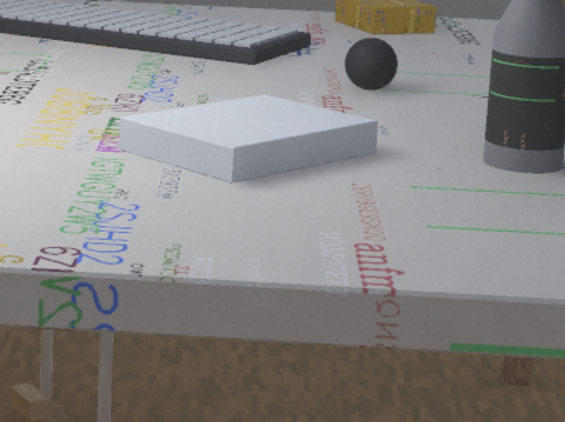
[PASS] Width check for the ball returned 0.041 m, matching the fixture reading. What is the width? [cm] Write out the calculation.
True size = 4.1 cm (your figure)
So the width is 4.1 cm.
